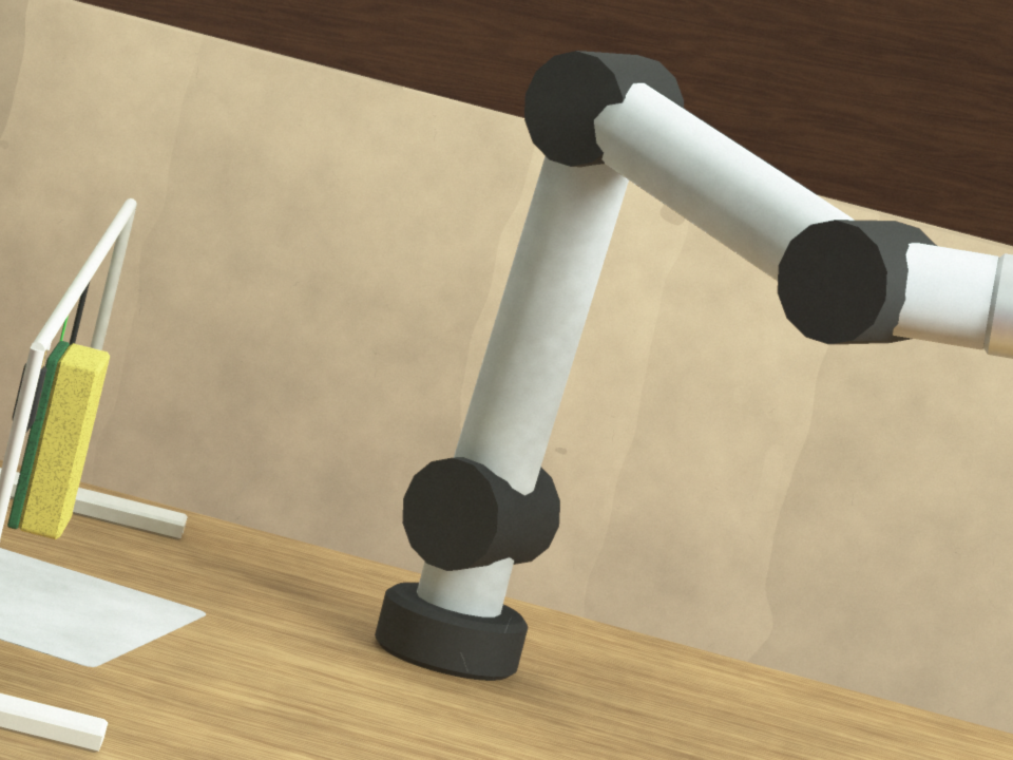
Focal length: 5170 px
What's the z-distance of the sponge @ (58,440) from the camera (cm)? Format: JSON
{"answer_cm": 279}

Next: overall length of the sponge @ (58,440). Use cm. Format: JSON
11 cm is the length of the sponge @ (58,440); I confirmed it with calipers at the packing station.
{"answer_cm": 11}

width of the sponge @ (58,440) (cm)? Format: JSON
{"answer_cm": 3}

